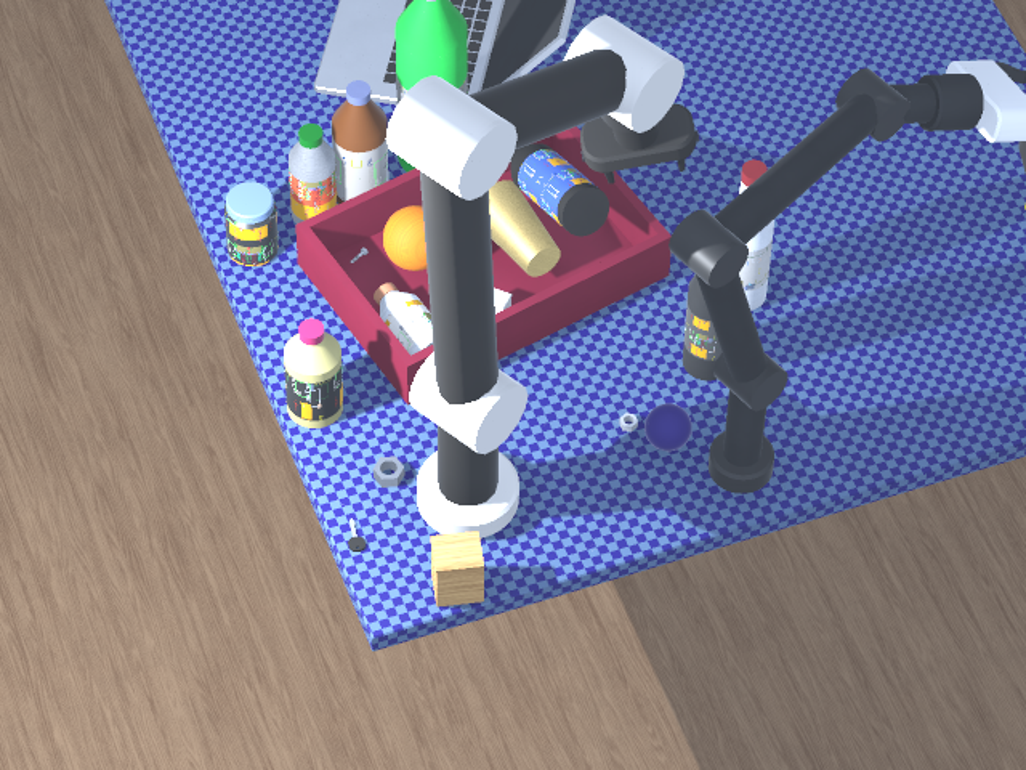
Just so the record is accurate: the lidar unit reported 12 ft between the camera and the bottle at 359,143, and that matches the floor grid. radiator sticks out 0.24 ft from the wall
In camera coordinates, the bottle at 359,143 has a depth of 12 ft.
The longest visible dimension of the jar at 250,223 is 0.3 ft.
